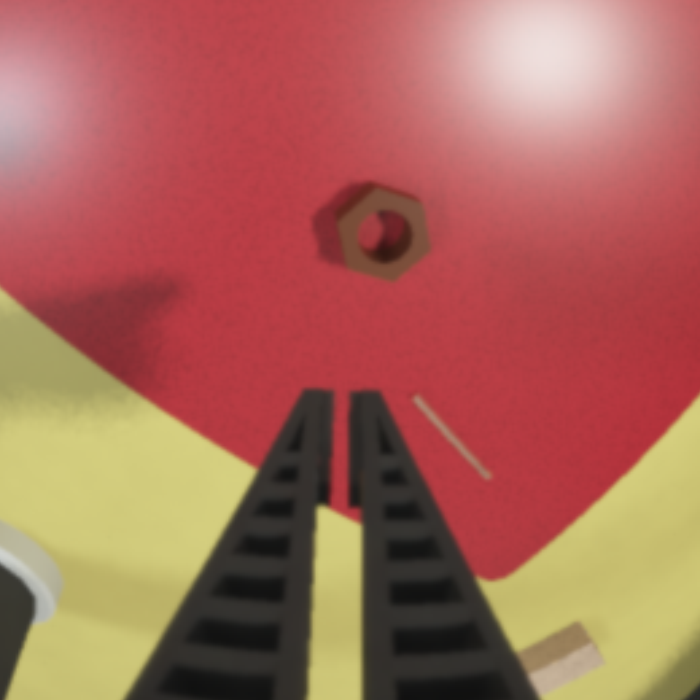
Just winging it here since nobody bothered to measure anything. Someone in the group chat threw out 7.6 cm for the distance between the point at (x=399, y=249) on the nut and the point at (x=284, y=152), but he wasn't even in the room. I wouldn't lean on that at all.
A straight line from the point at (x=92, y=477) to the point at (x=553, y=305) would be 24.2 cm long.
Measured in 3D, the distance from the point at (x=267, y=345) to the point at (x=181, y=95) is 10.8 cm.
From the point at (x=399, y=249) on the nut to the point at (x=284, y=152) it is 5.8 cm.
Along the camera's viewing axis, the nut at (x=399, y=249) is 20.5 cm out.
